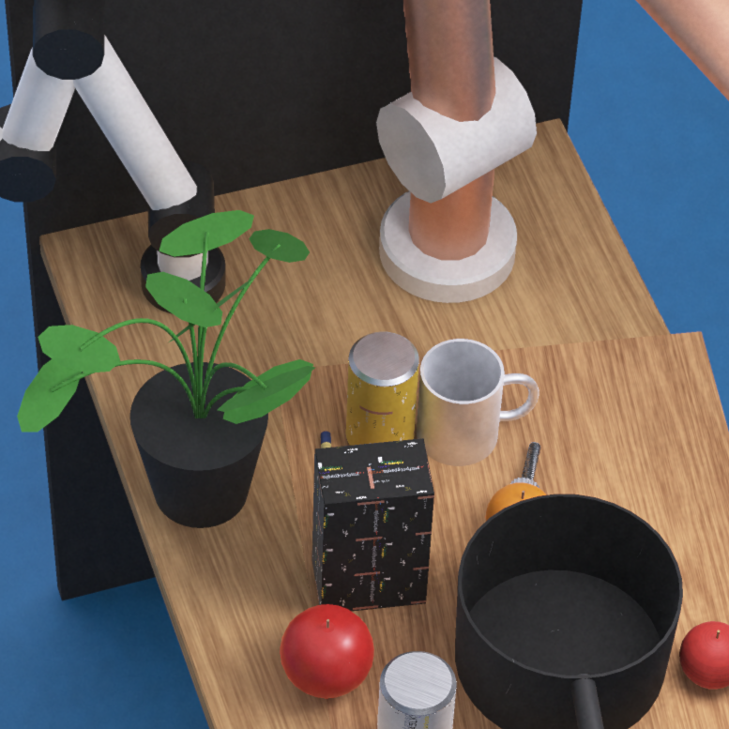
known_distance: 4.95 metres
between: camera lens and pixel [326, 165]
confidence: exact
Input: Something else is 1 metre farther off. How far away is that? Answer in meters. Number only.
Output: 5.95
